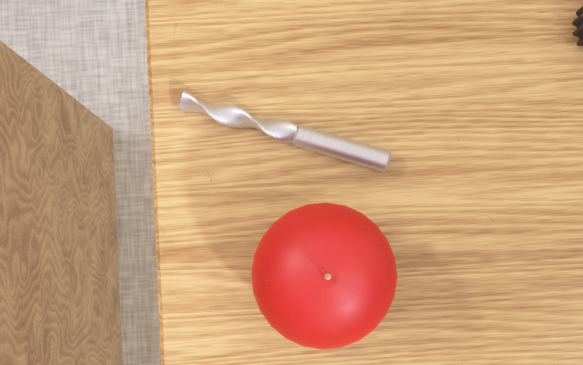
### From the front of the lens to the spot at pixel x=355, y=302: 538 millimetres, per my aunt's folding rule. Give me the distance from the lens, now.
The camera is 538 millimetres from the spot at pixel x=355, y=302.

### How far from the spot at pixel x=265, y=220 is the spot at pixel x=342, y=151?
It comes to 67 millimetres.

